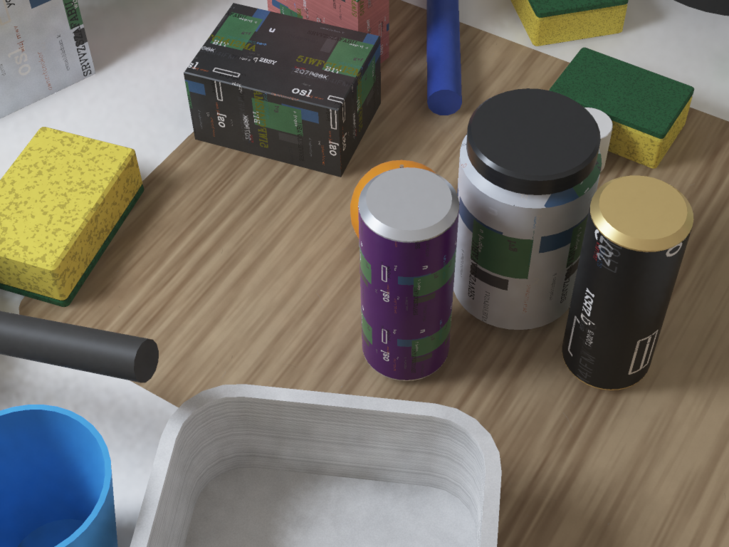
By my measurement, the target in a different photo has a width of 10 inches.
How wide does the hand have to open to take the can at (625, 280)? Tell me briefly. Around 2 inches, I'd say.
